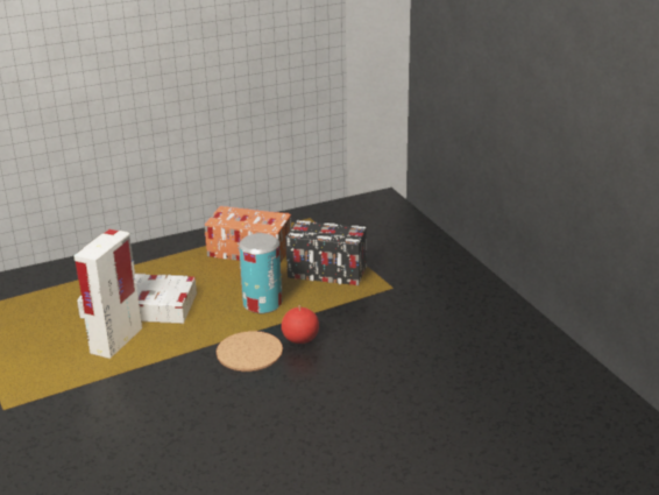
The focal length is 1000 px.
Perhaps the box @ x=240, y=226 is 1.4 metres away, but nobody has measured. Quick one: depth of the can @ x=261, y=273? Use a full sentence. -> The can @ x=261, y=273 sits 1.64 metres from the camera.
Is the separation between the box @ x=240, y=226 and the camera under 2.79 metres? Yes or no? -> Yes.
